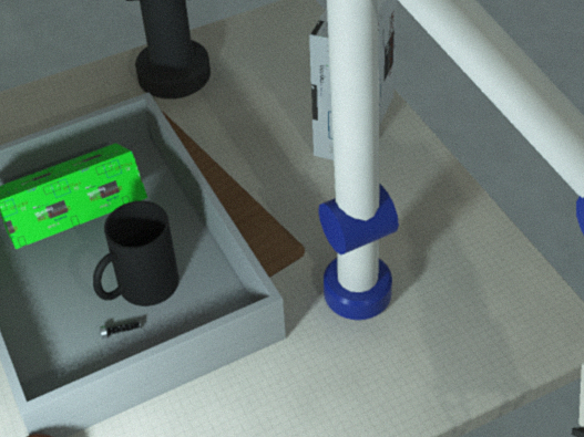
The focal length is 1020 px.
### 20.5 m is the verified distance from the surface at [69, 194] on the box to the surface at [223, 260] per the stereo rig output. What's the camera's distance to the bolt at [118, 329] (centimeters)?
118.8 cm

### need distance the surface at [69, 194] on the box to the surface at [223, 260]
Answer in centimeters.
About 20.5 cm, going by the photo. Is 20.5 m a typo?

